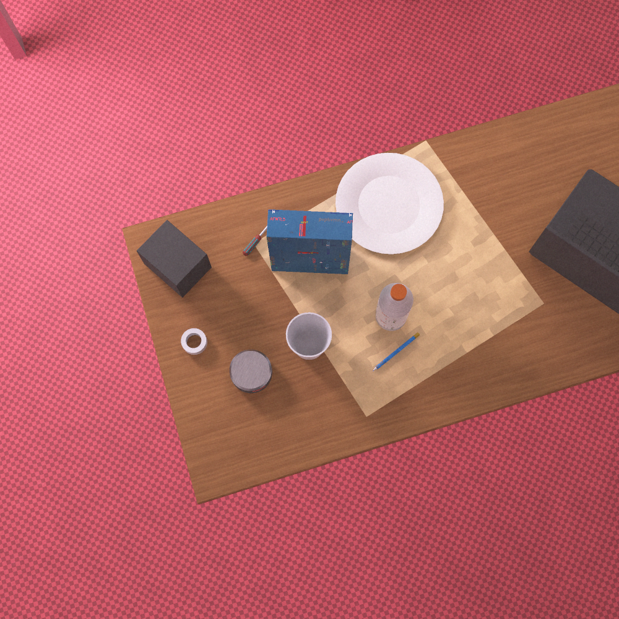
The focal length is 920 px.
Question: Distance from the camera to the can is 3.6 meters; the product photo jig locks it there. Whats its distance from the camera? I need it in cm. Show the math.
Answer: Depth ≈ 360.0 cm (given)
So the depth is 360.0 cm.
